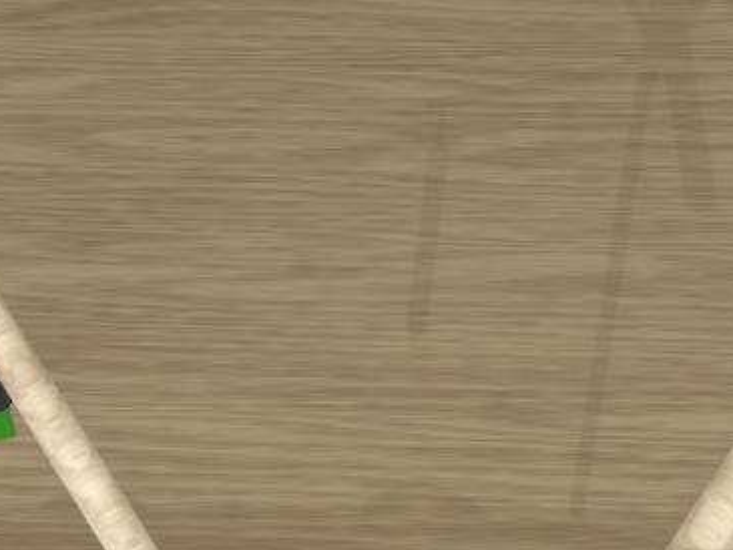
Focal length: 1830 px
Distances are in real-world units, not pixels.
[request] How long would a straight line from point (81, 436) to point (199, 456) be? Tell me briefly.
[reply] Going straight from point (81, 436) to point (199, 456) covers 124.4 cm.
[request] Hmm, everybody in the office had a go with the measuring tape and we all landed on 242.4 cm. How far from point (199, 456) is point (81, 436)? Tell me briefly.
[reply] The distance from point (81, 436) to point (199, 456) is 242.4 cm.
